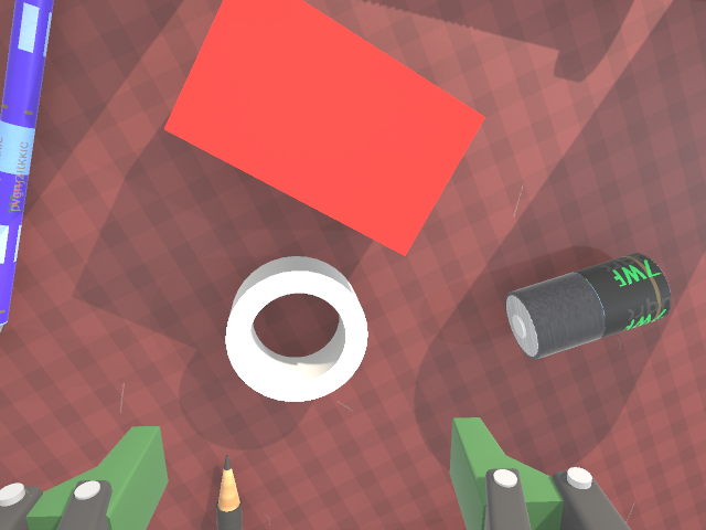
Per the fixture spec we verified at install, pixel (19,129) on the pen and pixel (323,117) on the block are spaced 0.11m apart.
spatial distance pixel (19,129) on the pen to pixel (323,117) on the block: 0.11m
